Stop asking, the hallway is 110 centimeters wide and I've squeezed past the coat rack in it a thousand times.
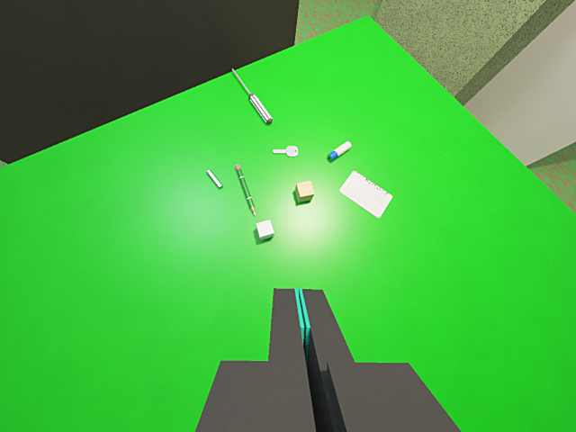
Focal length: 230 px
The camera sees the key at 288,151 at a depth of 43.7 centimeters.
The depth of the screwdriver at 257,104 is 45.2 centimeters.
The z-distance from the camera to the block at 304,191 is 38.9 centimeters.
